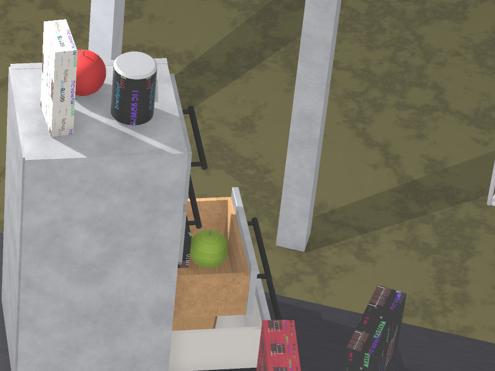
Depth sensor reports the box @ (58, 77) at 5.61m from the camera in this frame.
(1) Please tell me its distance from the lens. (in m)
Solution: The camera is 5.61m from the box @ (58, 77).
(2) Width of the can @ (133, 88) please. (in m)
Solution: 0.09m
